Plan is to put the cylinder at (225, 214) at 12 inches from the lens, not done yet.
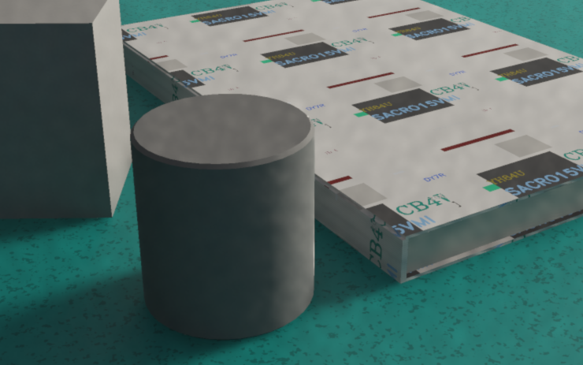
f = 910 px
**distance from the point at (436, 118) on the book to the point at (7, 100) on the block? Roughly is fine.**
roughly 6 inches

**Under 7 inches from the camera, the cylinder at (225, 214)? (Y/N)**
N.

